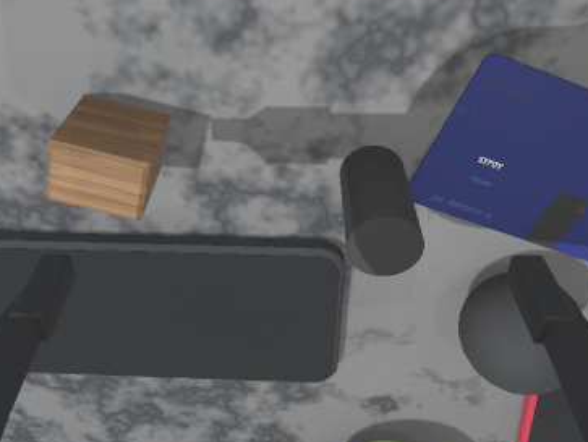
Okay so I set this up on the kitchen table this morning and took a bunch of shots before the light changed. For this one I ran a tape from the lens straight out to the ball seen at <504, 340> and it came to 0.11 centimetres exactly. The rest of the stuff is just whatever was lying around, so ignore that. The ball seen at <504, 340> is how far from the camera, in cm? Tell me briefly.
I think there's been a mix-up: it looks like 18.1 centimetres, not 0.11 centimetres.
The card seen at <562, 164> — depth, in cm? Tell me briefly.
That's 18 centimetres.
